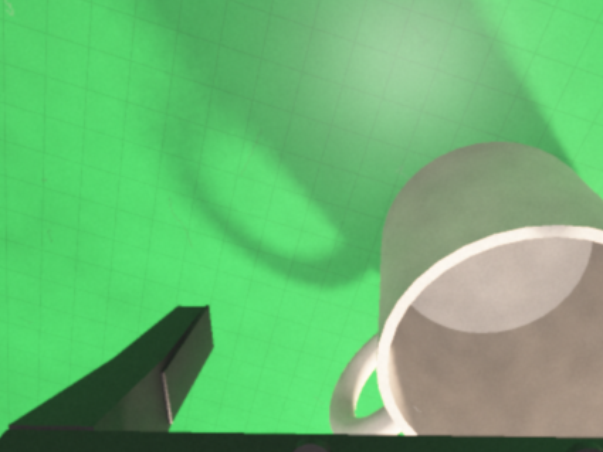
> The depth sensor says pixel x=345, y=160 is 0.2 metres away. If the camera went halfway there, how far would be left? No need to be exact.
0.1 metres
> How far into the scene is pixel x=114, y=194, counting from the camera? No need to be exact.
Around 0.22 metres
